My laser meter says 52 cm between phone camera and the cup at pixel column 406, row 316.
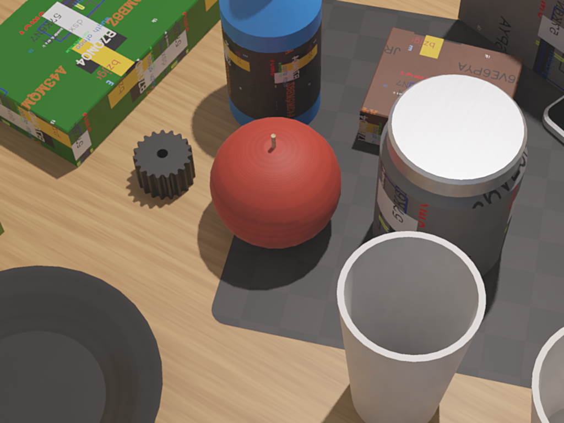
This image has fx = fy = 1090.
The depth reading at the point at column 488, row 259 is 55.7 cm.
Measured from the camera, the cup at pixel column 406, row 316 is 52 cm away.
